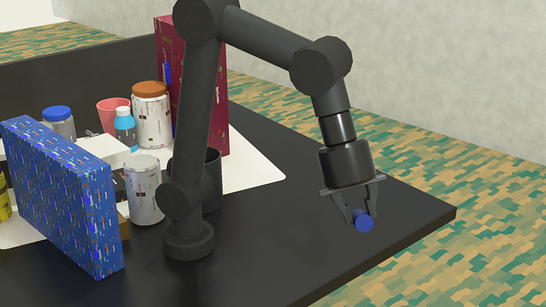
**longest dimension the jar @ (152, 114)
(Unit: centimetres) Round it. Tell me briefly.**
Along its longest axis, the jar @ (152, 114) measures 16cm.

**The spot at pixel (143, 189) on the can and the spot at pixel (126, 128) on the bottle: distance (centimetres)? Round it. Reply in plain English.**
Straight-line distance, the spot at pixel (143, 189) on the can to the spot at pixel (126, 128) on the bottle: 32cm.

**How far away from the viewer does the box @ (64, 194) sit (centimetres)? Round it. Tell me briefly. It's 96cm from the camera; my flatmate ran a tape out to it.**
The scene depth at the box @ (64, 194) is 96cm.

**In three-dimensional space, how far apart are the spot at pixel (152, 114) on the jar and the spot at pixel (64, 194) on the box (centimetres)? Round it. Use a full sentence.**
A straight line from the spot at pixel (152, 114) on the jar to the spot at pixel (64, 194) on the box would be 45cm long.

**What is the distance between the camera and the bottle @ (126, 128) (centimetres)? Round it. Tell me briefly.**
The distance between the lens and the bottle @ (126, 128) is 137cm.

